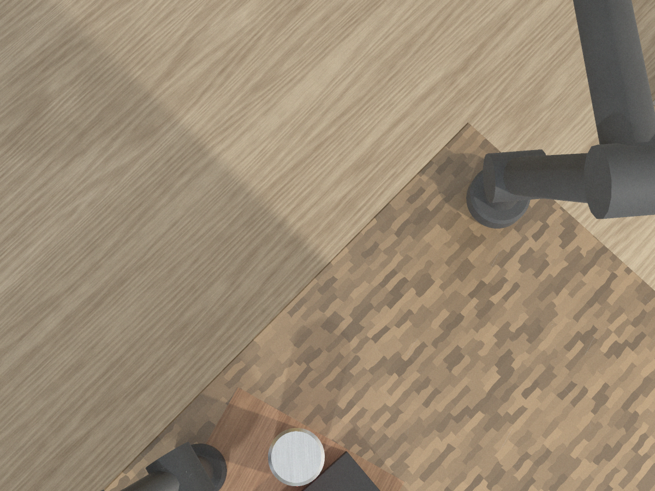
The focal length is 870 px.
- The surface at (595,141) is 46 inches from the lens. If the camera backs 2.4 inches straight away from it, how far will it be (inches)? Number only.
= 48.4
